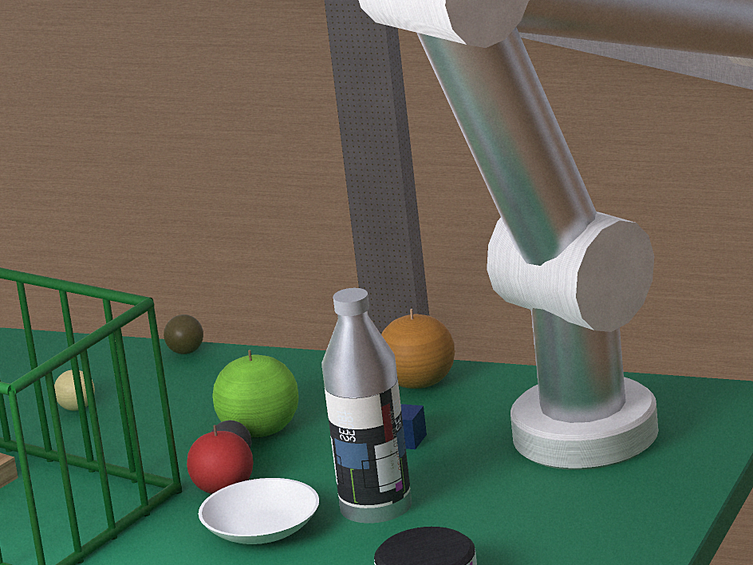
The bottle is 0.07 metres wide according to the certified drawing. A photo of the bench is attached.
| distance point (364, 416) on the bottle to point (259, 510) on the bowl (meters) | 0.17 |
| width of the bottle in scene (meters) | 0.07 |
